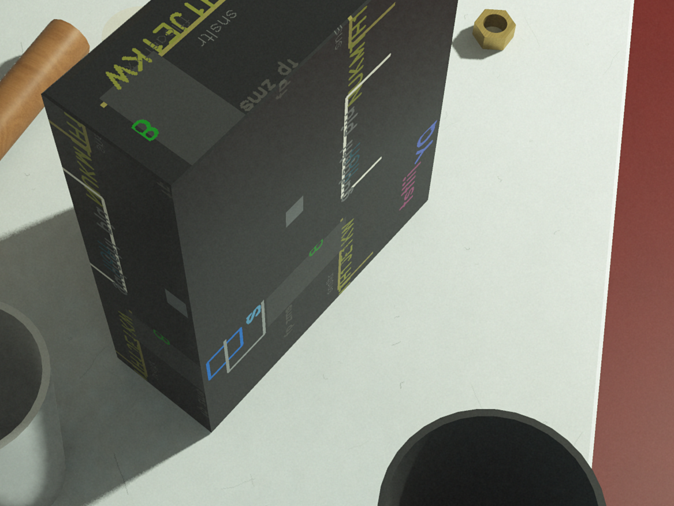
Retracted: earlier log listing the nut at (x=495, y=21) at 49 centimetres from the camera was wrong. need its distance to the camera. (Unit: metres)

Roughly 0.699m.

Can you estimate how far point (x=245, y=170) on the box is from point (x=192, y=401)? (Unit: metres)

Somewhere around 0.155m.

